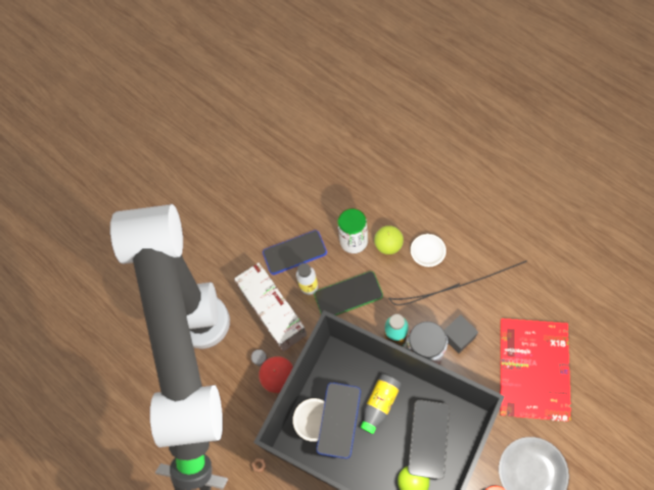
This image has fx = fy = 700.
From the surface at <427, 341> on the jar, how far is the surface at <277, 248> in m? 0.45
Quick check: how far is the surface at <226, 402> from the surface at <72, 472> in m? 0.37
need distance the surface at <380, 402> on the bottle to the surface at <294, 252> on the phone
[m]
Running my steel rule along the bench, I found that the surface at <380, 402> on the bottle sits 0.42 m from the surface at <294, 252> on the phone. 0.42
